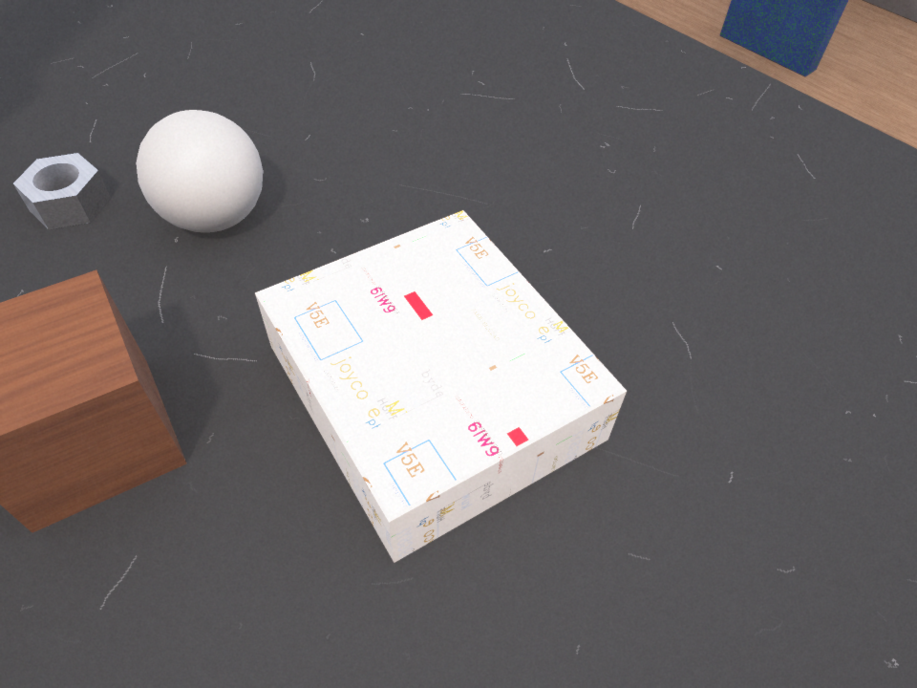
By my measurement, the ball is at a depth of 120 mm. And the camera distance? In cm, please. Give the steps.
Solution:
Distance from the camera = 12.0 cm, as given
No estimate is needed, so the answer is 12.0 cm.
